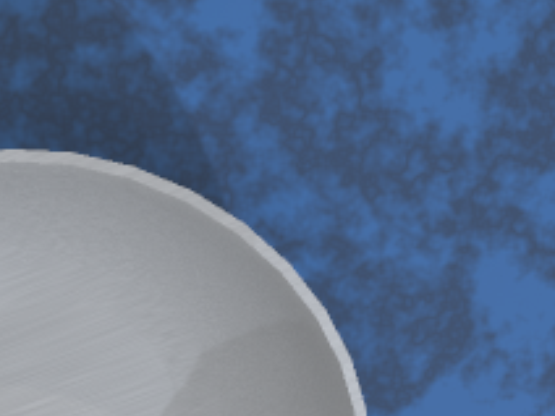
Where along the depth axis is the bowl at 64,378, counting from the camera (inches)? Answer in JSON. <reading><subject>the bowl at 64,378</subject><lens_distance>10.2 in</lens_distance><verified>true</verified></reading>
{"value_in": 10.2}
